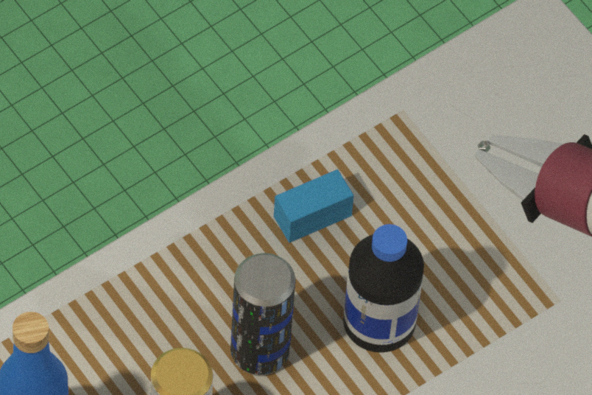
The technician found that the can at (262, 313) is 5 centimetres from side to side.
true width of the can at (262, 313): 5 centimetres.
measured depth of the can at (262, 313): 306 centimetres.
